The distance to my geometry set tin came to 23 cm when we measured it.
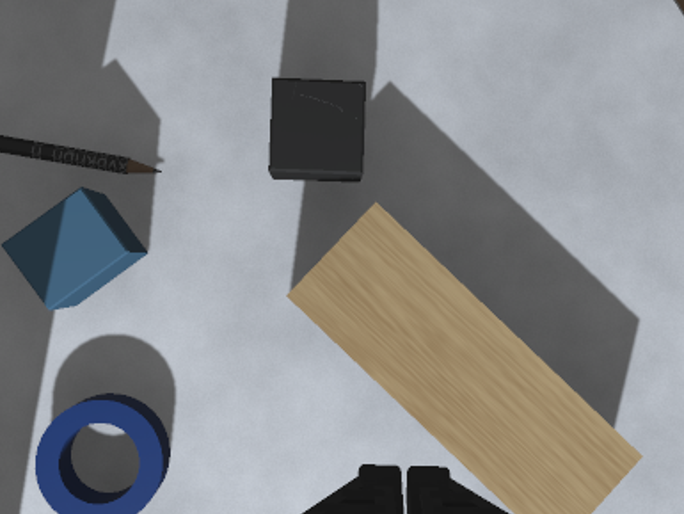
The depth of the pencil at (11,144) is 39.5 cm.
